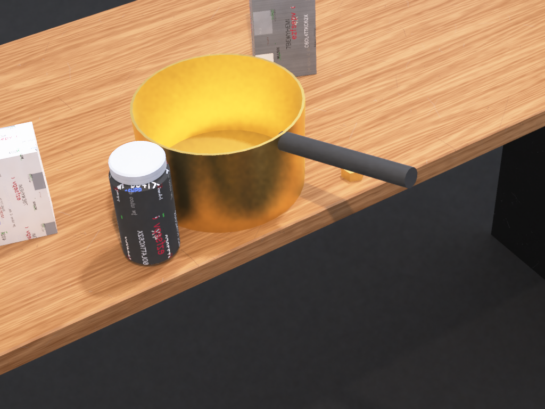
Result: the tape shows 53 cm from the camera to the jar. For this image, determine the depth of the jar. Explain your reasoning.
Depth = 53.0 cm (your figure)
Answer: 53.0 cm
